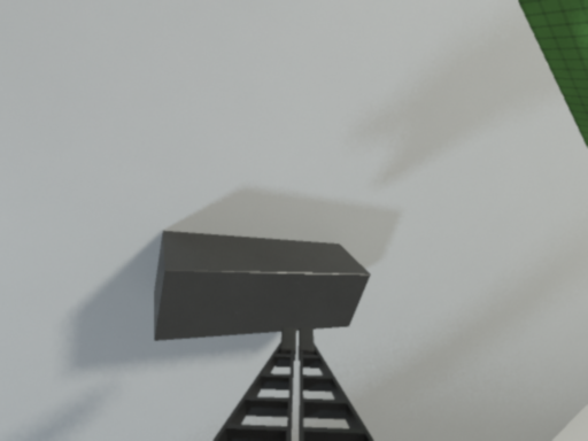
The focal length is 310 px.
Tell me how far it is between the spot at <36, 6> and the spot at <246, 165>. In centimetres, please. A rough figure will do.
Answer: 13 cm
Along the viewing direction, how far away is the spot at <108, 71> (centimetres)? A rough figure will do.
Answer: 16 cm
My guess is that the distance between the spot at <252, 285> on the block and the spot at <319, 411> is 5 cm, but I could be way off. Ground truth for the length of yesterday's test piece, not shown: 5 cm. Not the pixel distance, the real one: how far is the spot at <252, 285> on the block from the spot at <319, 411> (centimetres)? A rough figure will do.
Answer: 9 cm
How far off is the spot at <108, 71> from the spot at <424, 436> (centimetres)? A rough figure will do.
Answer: 67 cm
